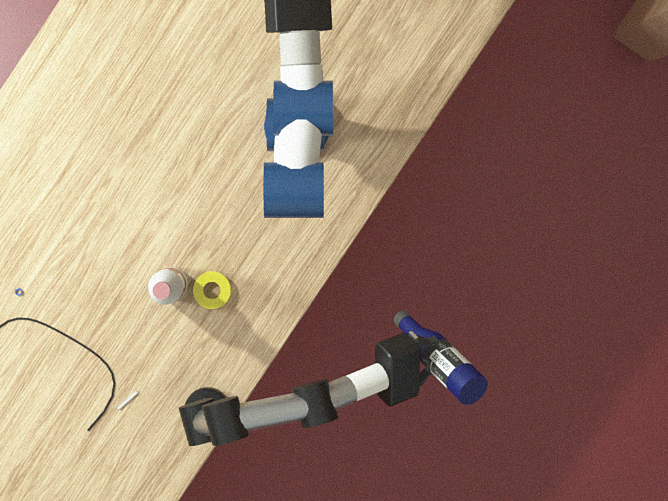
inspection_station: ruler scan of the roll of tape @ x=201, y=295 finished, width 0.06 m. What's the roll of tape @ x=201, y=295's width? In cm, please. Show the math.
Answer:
True size = 6.0 cm (as stated)
So the width is 6.0 cm.
